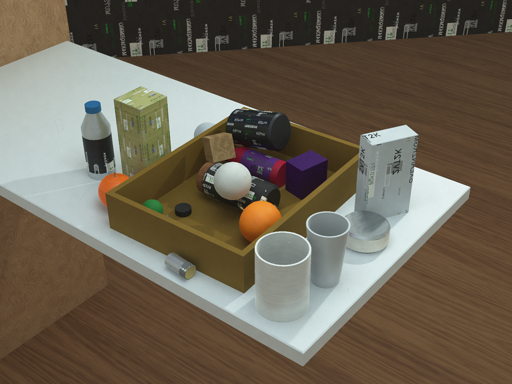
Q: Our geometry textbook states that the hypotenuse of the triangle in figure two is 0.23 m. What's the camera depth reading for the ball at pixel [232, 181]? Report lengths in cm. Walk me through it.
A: True size ≈ 6.5 cm
Endpoints: (219, 167), (246, 194)
Size in pixels = √((246 - 219)² + (194 - 167)²) = 38 px
Focal length ≈ 750 px
Distance = focal length · true size / size in pixels = 750 · 6.5 / 38 = 128.3 cm
